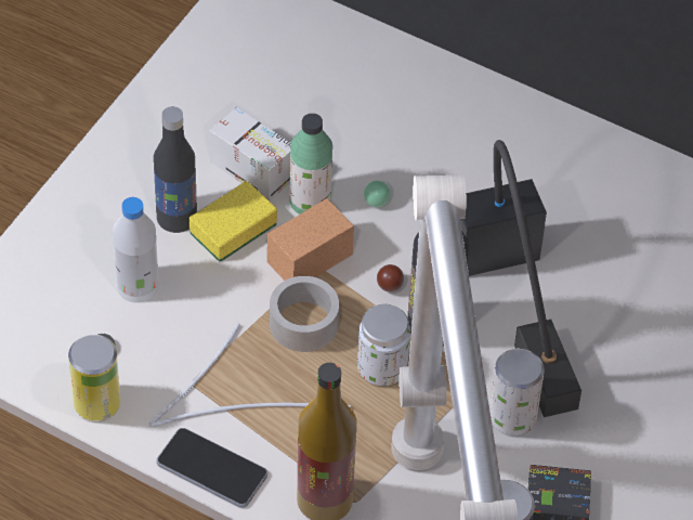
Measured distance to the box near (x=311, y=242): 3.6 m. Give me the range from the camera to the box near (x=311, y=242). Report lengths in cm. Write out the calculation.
Depth ≈ 360.0 cm (given)
There's nothing to calculate: the depth is 360.0 cm.
